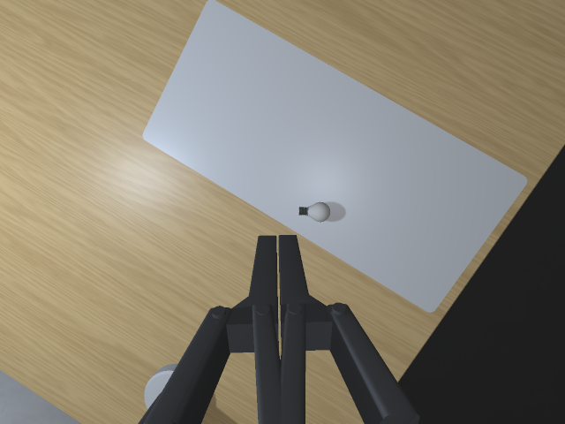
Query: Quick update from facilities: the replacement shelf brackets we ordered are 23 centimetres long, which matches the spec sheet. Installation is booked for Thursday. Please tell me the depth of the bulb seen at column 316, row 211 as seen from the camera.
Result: 41.1 centimetres
